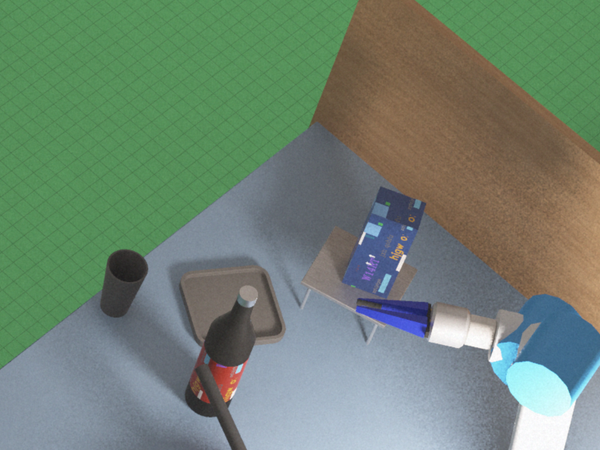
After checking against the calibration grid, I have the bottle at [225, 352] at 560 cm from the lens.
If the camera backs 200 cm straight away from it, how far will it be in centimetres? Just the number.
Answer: 760
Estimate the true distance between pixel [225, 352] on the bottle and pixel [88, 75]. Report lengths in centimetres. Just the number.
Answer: 187
